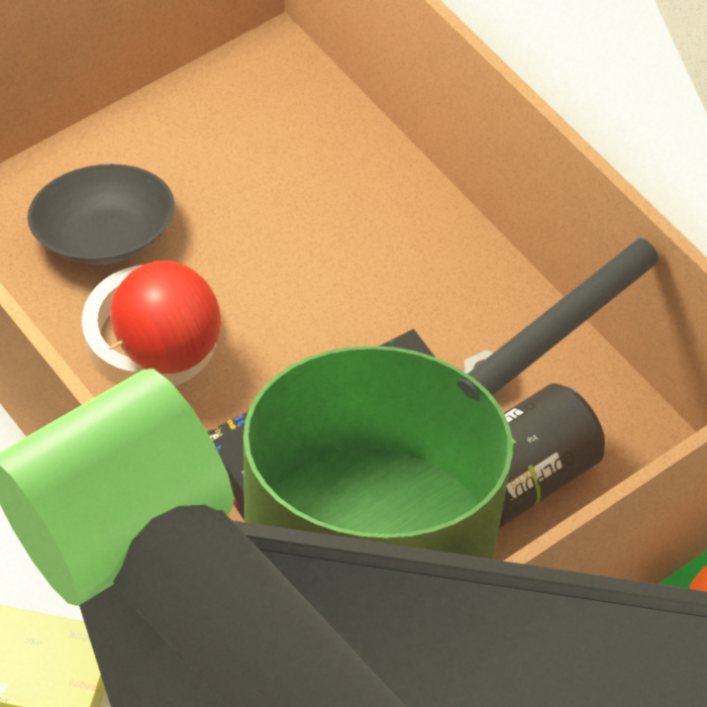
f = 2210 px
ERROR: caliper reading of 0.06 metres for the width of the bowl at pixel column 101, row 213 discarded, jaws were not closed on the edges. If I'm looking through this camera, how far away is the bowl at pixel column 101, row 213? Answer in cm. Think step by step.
Physical size ~ 10.9 cm
Edge pixels: (27, 214), (172, 214)
Apparent size = 172 - 27 = 145 px
Distance = focal length * physical size / apparent size = 2210 * 10.9 / 145 = 166.1 cm
